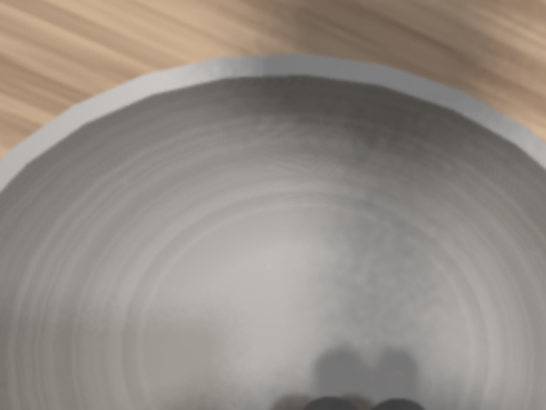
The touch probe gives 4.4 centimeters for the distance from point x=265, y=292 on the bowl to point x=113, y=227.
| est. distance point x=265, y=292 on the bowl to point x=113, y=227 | 4.4 centimeters |
